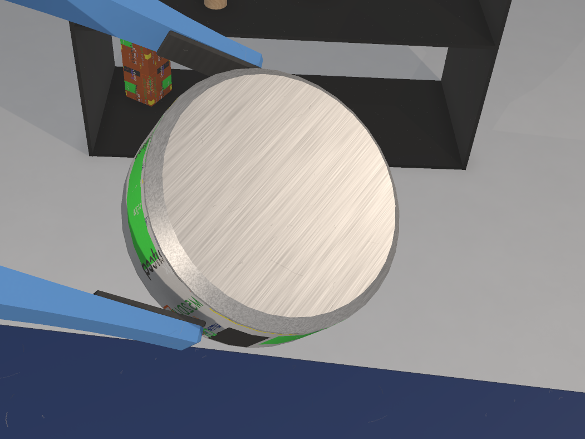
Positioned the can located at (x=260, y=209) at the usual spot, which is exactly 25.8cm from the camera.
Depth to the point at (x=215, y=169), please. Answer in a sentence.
The depth is 25.5cm.
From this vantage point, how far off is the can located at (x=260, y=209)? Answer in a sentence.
You said it's 25.8cm.
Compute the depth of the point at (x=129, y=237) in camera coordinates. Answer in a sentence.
It's 26.5cm away.
